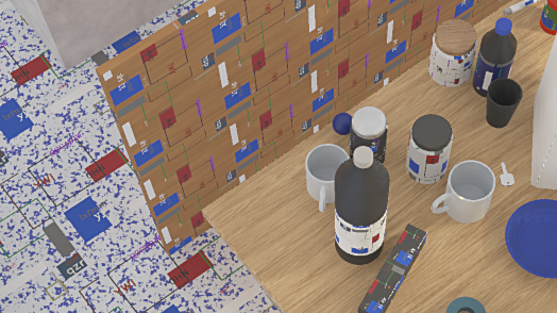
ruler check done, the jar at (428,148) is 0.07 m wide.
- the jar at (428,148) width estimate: 0.07 m.
